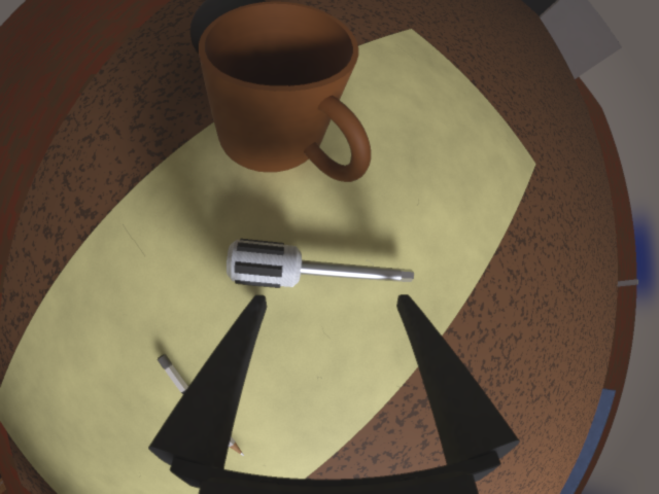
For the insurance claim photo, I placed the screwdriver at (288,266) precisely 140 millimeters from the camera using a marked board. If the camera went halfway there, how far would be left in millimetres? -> 70 millimeters
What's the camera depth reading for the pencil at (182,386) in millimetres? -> About 130 millimeters
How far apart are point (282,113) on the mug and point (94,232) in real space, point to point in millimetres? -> About 157 millimeters
